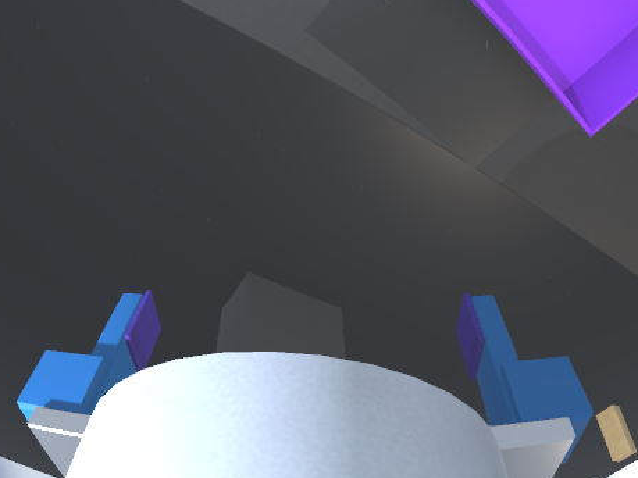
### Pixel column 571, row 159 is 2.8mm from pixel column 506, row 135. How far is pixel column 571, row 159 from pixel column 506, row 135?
2.8mm can't be right. It looks like about 92mm.

